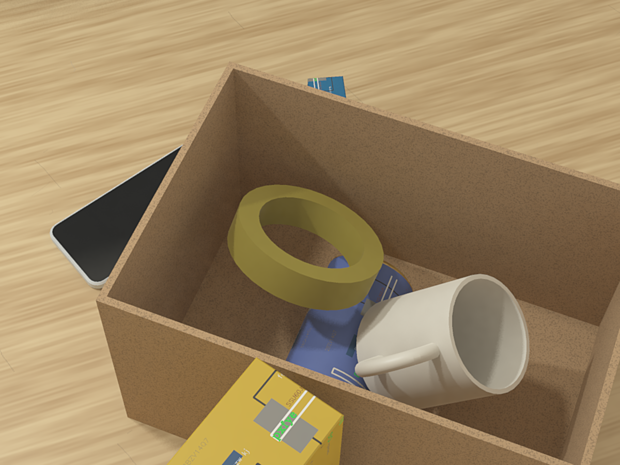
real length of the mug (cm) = 11
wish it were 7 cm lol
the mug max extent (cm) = 11
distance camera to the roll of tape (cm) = 78
